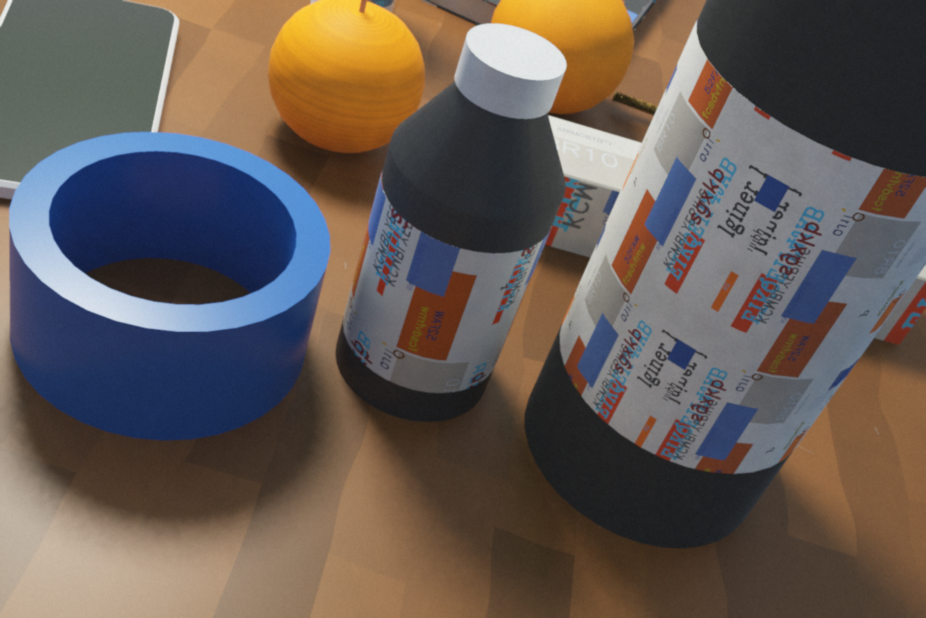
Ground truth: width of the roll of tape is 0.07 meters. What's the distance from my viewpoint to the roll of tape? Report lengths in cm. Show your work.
Actual span ≈ 7.0 cm (as stated)
Endpoints: (9, 286), (321, 286)
Apparent span = 321 - 9 = 312 px
Focal length ≈ 1090 px
Distance from the camera = focal length × actual span / apparent span = 1090 × 7.0 / 312 = 24.5 cm
